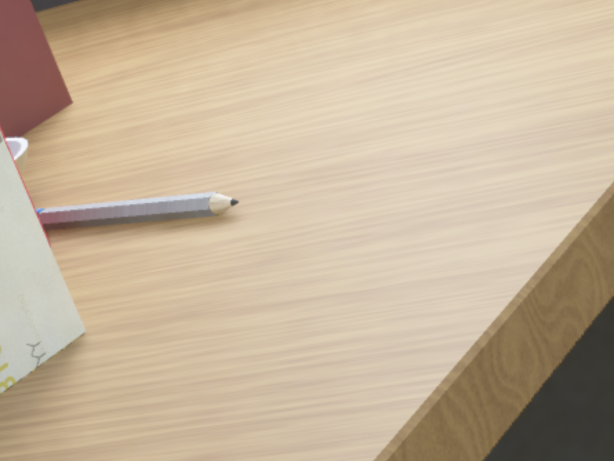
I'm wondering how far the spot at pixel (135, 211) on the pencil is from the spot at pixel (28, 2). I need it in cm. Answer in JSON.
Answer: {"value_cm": 29.6}
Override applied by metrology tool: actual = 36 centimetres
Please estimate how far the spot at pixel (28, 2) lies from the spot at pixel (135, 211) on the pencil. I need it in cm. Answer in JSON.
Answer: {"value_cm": 36}
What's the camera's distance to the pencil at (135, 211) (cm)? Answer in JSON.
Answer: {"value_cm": 123.5}
